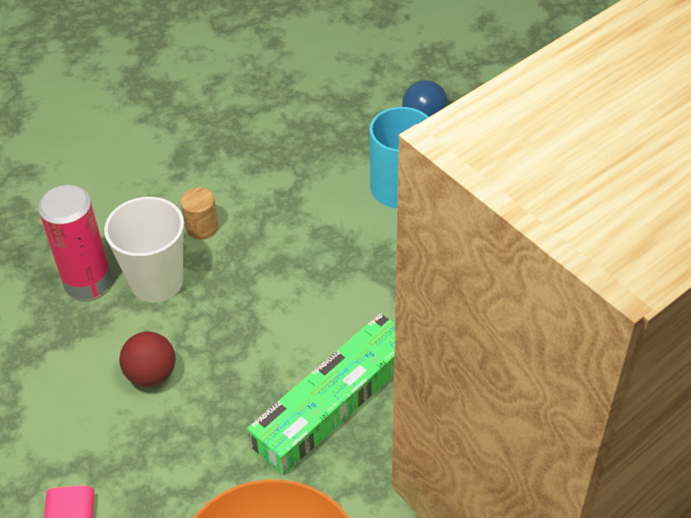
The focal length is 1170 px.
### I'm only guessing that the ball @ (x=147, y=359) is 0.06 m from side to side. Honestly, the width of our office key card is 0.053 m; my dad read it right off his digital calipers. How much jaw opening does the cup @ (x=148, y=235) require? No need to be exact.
0.07 m

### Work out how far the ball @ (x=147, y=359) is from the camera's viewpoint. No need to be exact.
1.17 m

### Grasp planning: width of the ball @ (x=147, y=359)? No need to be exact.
0.05 m

